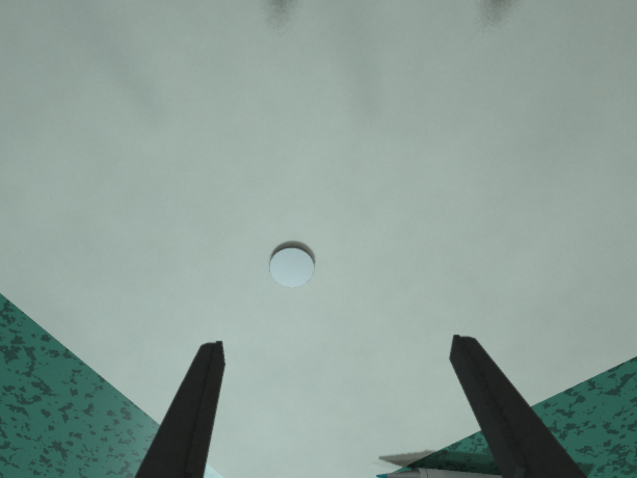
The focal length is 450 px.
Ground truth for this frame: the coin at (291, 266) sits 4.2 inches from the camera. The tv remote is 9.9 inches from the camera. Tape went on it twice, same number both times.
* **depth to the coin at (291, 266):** 4.2 inches
